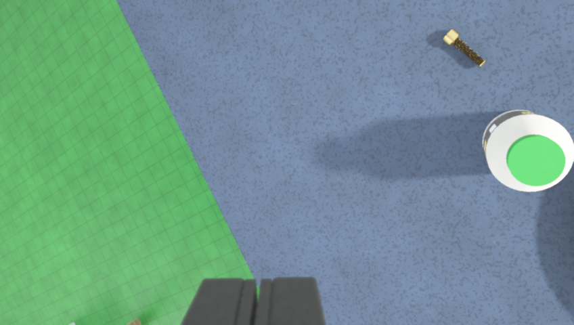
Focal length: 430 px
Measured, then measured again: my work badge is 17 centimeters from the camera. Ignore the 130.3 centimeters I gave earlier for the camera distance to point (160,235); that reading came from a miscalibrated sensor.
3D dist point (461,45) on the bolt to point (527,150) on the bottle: 12.8 centimeters.
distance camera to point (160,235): 149.9 centimeters.
